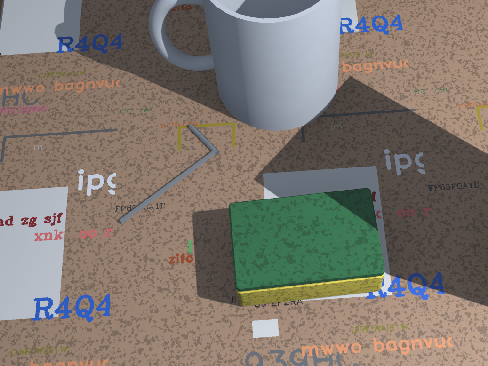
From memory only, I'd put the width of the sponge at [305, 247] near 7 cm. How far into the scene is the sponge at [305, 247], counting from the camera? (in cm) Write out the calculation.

Physical size ≈ 8.7 cm
Edge pixels: (232, 255), (379, 238)
Apparent size = sqrt((379 - 232)^2 + (255 - 238)^2) = 148 px
Focal length ≈ 800 px
Depth = focal length * physical size / apparent size = 800 * 8.7 / 148 = 47.0 cm
